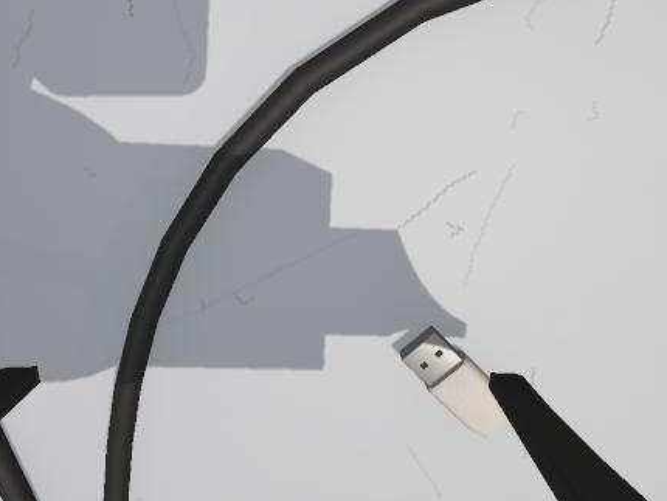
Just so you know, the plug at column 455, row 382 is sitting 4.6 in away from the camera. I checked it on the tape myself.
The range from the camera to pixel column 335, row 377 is 4.9 in.
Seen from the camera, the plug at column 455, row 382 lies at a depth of 4.6 in.
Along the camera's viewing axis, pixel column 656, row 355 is 4.9 in out.
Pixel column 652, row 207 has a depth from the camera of 4.4 in.
